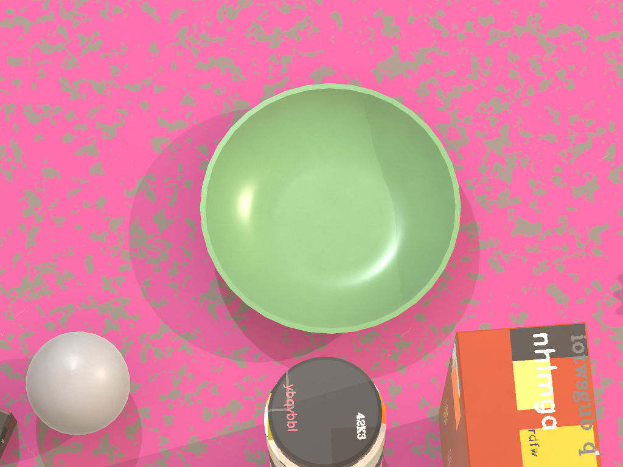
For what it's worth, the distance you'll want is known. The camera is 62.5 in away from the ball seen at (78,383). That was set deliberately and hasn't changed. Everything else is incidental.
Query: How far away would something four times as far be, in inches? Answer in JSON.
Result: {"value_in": 250}
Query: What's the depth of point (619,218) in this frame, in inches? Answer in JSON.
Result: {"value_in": 66.4}
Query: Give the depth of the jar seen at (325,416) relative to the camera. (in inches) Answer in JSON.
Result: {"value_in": 57.6}
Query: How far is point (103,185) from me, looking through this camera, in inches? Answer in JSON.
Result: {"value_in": 66.8}
